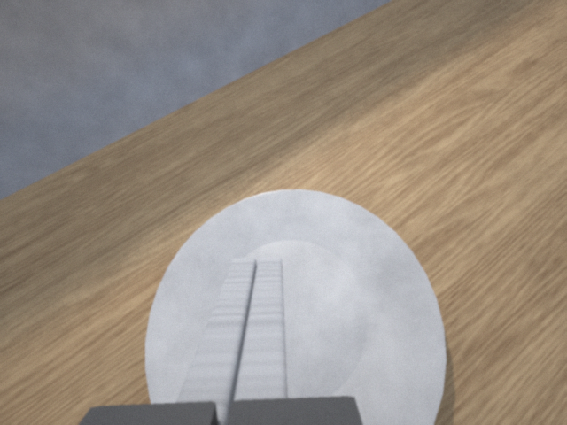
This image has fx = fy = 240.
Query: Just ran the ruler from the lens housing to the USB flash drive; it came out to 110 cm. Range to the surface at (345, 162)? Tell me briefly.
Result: Maybe 30.1 cm.
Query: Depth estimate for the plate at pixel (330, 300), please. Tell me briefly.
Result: It's roughly 21.7 cm from the lens.
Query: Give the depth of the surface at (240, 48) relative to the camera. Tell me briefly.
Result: Somewhere near 53.9 cm.
